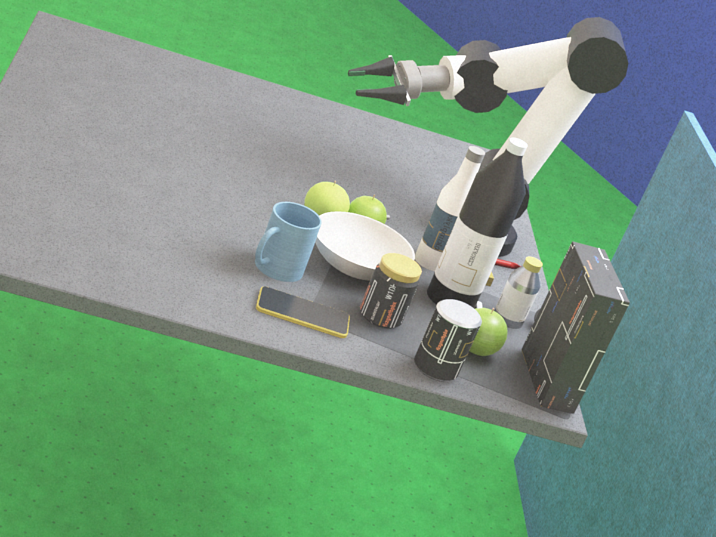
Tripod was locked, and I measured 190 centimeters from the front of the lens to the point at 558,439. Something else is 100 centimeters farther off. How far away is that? 290 centimeters
